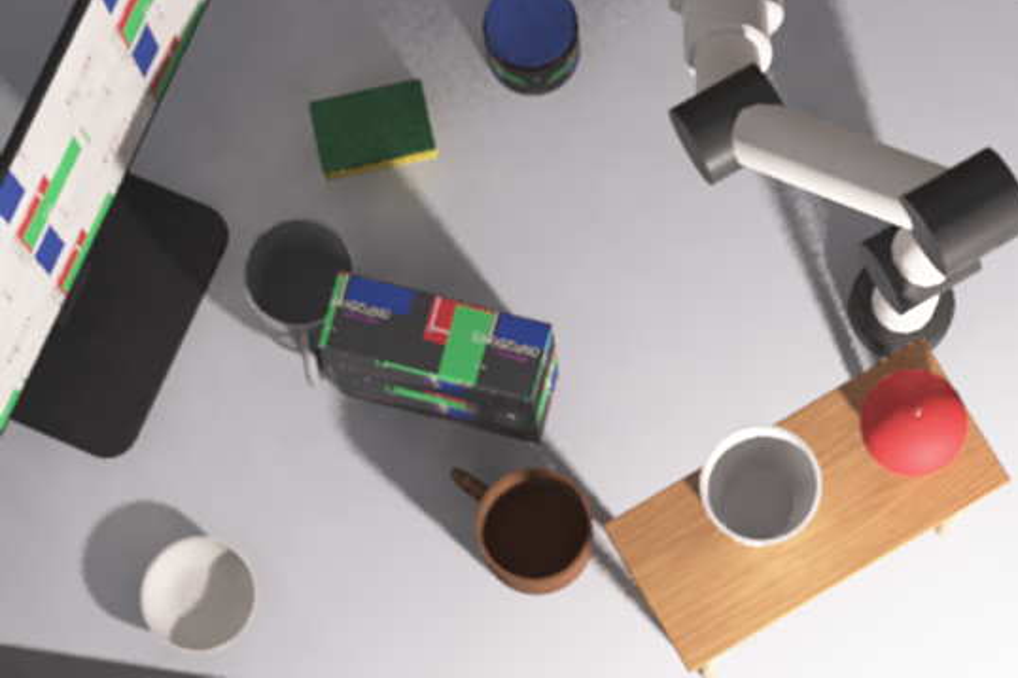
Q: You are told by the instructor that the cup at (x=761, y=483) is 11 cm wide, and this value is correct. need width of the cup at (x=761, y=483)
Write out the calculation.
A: Actual size ≈ 11.0 cm, as given
Answer: 11.0 cm
